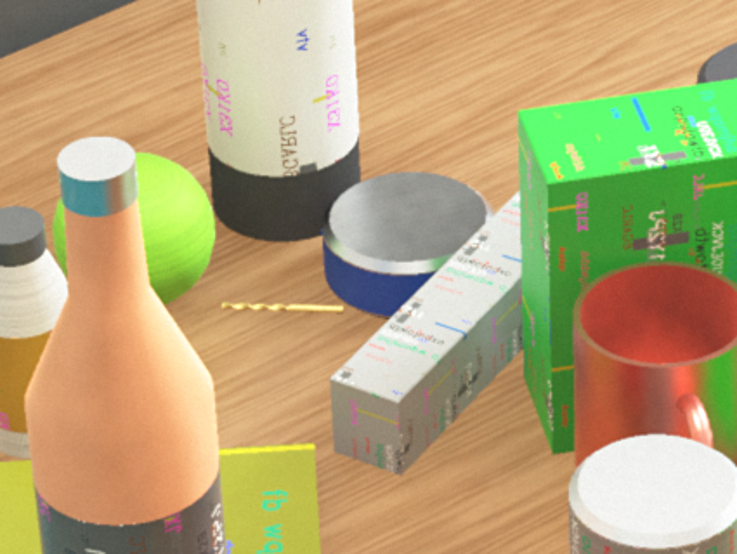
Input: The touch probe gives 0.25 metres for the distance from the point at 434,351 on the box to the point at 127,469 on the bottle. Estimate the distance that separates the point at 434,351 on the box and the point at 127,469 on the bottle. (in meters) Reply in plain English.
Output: It comes to 0.25 metres.
